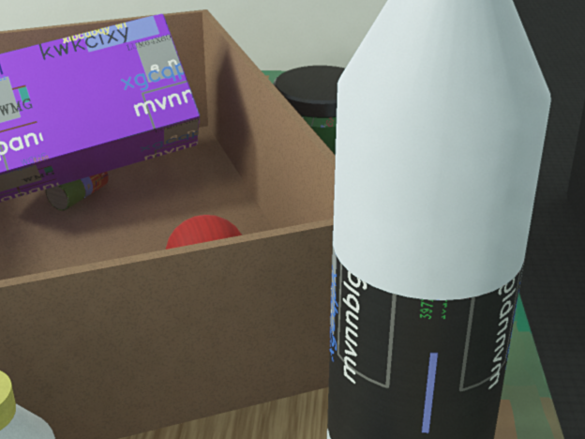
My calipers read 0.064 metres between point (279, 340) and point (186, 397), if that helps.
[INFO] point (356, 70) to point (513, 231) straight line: 0.093 metres.
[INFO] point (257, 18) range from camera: 0.976 metres.
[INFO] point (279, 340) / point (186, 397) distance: 0.064 metres.
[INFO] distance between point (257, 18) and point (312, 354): 0.548 metres.
